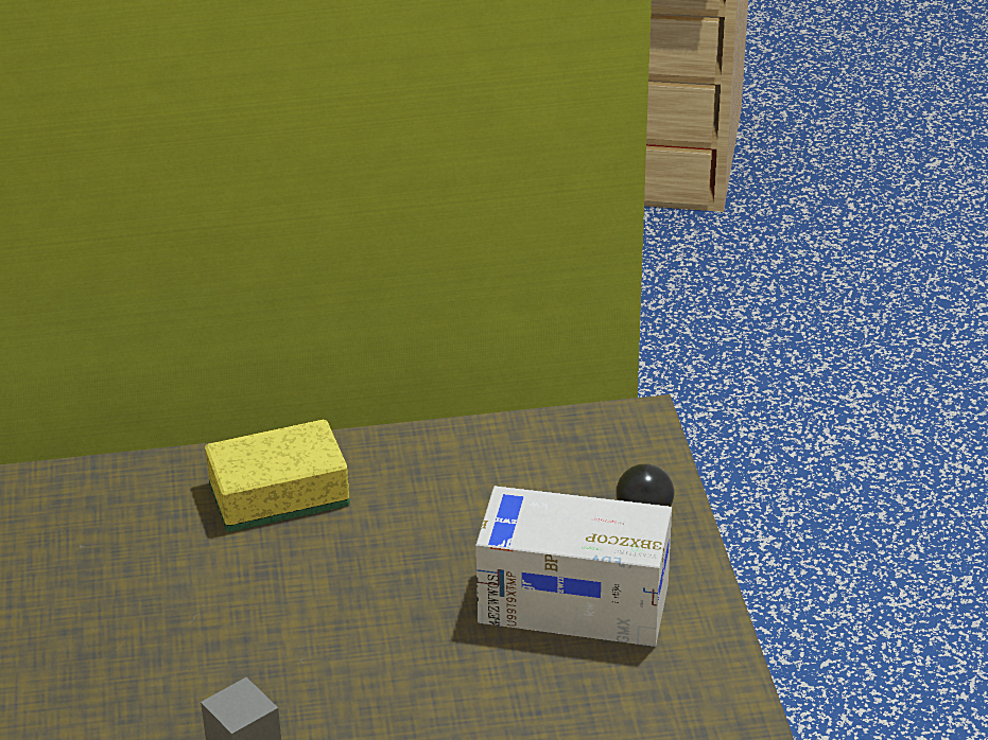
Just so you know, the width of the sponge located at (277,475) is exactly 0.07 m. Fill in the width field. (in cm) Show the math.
Real size ≈ 7.0 cm (from the question)
There's nothing to calculate: the width is 7.0 cm.
